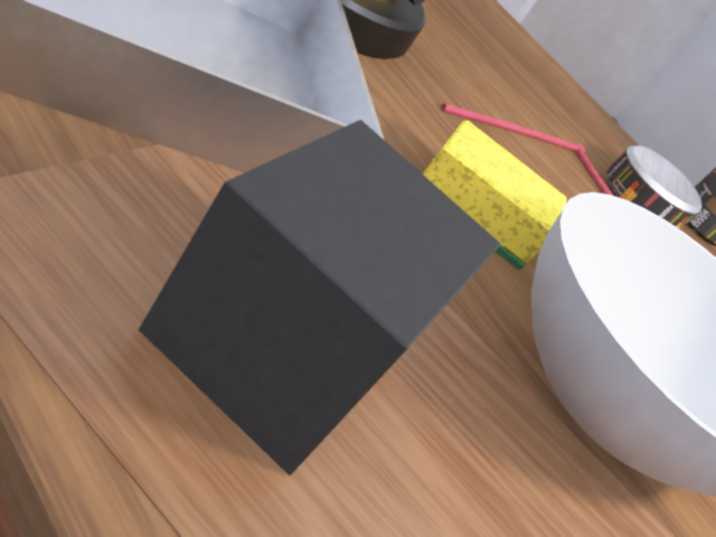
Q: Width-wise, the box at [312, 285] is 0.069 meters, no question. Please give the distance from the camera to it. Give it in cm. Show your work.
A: Actual span: about 6.9 cm, as given
Edge pixels: (216, 198), (396, 360)
Span in pixels = sqrt((396 - 216)^2 + (360 - 198)^2) = 242 px
Focal length: about 790 px
Depth = focal length * actual span / span in pixels = 790 * 6.9 / 242 = 22.5 cm
